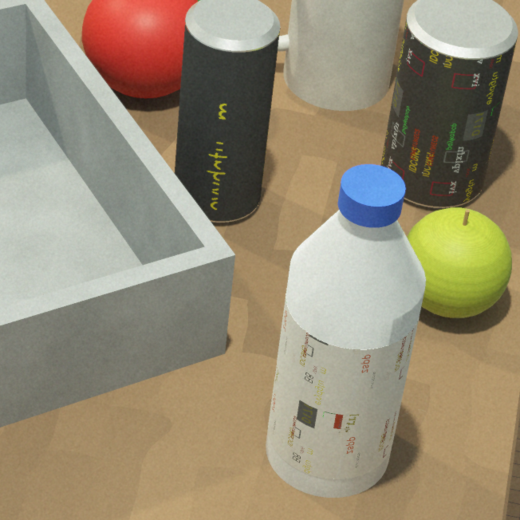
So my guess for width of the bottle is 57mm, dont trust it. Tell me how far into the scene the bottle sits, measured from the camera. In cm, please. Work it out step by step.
Physical size ≈ 6.5 cm
Opposite edges: (283, 321), (414, 340)
Apparent size = √((414 - 283)² + (340 - 321)²) = 132 px
Focal length ≈ 1770 px
Depth = focal length × physical size / apparent size = 1770 × 6.5 / 132 = 87.2 cm
